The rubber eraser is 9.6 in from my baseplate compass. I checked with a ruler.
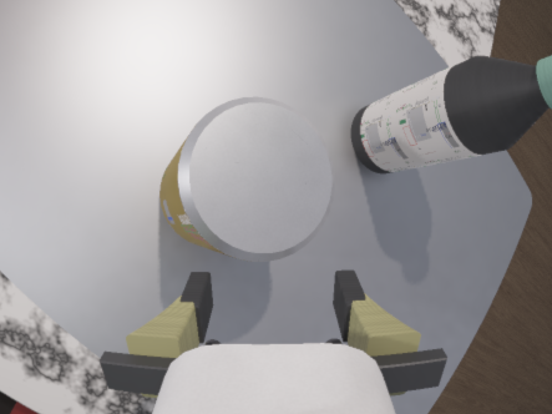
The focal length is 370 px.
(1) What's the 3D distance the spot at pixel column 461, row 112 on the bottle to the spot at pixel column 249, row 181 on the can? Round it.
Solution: 5 in
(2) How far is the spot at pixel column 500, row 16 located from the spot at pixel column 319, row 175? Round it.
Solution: 84 in
